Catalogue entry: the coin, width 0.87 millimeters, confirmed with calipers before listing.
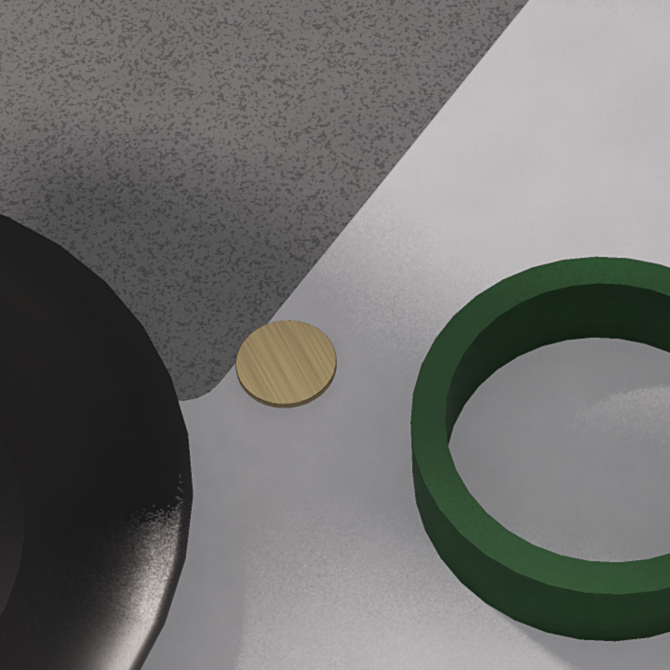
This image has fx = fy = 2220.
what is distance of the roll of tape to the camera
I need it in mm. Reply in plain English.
About 549 millimeters from the camera.
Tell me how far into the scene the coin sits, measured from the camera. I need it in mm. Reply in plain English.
Approximately 548 millimeters.
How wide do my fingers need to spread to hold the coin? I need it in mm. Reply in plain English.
0.87 millimeters can't be right. It looks like about 25 millimeters.
